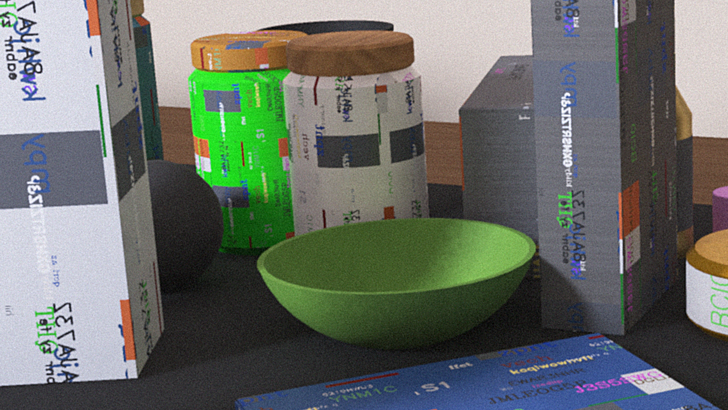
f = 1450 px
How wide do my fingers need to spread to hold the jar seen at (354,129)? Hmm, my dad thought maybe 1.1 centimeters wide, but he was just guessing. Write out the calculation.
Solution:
Depth ≈ 73.8 cm
Opposite edges: (287, 136), (423, 125)
Size in the image = √((423 − 287)² + (136 − 125)²) = 136 px
Physical size = depth × size in the image ÷ focal length = 73.8 × 136 ÷ 1450 = 6.9 cm
